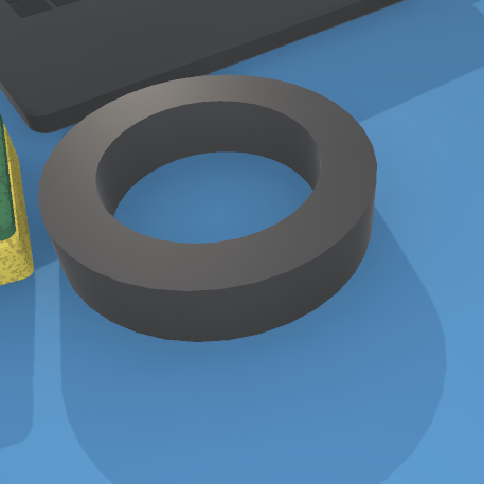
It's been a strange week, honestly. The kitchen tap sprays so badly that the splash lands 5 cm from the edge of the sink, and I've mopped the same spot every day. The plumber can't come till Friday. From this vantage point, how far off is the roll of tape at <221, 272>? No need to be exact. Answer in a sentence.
The distance between the lens and the roll of tape at <221, 272> is 18 cm.
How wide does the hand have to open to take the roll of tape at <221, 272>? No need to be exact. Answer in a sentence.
The width of the roll of tape at <221, 272> is 11 cm.
